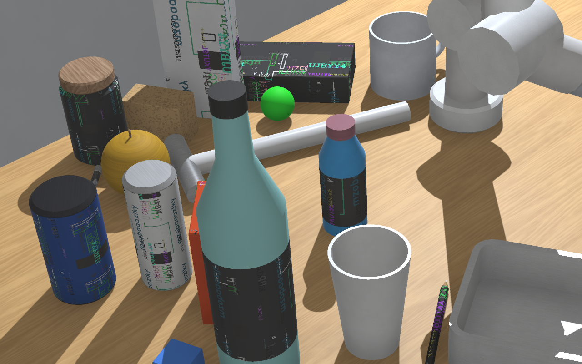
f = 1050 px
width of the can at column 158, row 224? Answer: 51 mm
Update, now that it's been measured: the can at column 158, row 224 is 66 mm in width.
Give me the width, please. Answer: 66 mm
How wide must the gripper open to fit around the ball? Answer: 53 mm
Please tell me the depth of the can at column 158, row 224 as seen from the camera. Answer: 1318 mm
